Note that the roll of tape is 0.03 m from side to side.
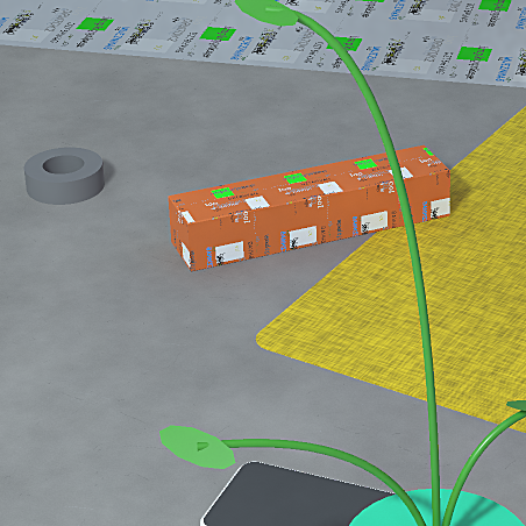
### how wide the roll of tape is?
0.03 m

